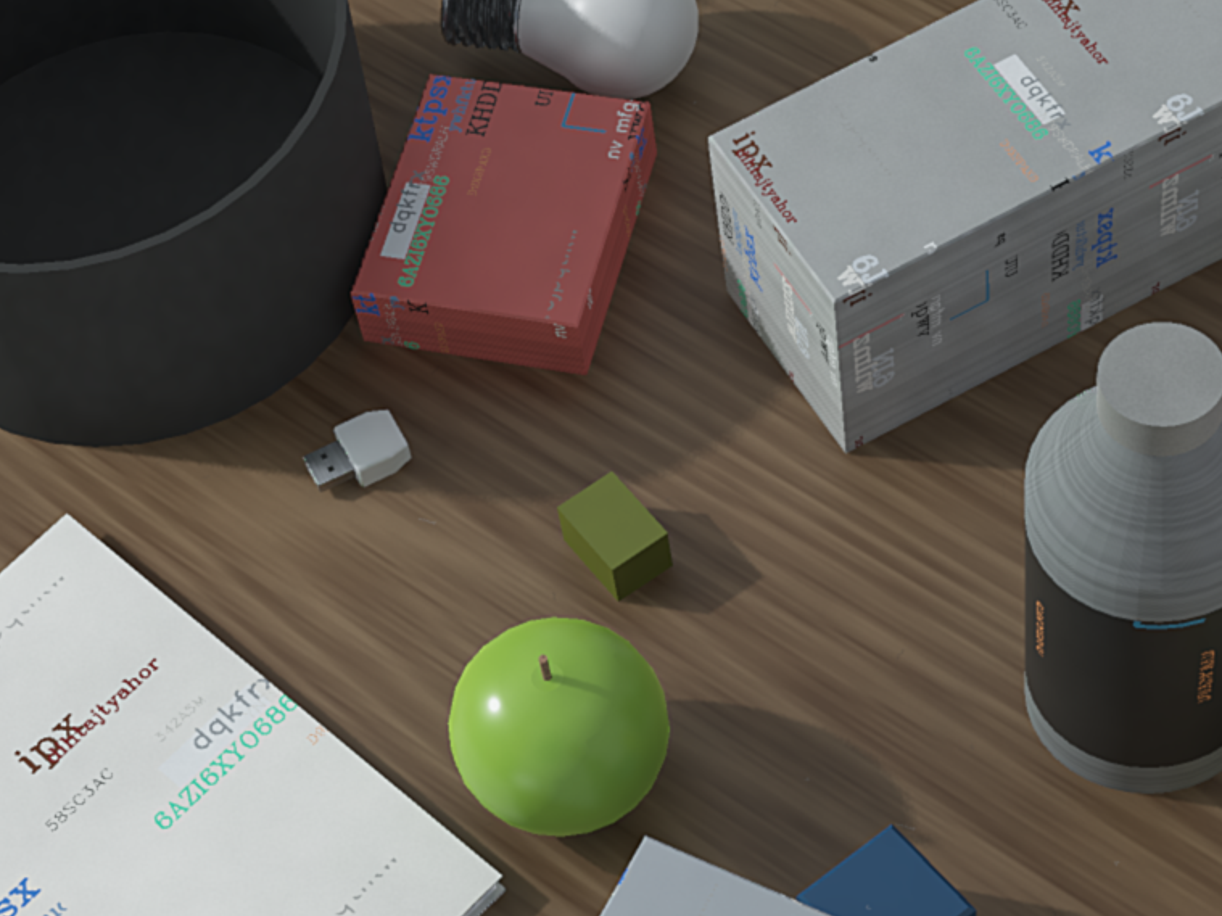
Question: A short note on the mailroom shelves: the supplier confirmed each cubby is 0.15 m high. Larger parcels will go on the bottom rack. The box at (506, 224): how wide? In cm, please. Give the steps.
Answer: Depth ≈ 104.4 cm
Opposite edges: (390, 185), (622, 258)
Apparent span = √((622 − 390)² + (258 − 185)²) = 243 px
Focal length ≈ 3420 px
Real span = depth × apparent span ÷ focal length = 104.4 × 243 ÷ 3420 = 7.4 cm
